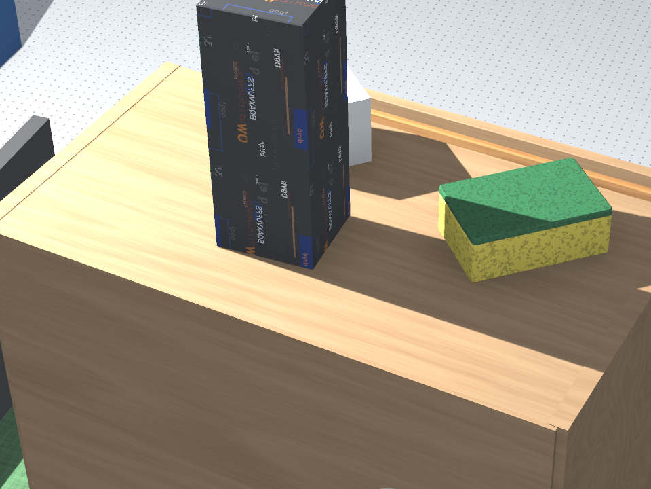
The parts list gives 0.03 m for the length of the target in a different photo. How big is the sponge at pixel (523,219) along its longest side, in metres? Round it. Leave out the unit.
0.12
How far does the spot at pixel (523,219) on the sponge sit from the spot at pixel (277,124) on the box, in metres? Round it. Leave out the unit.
0.19
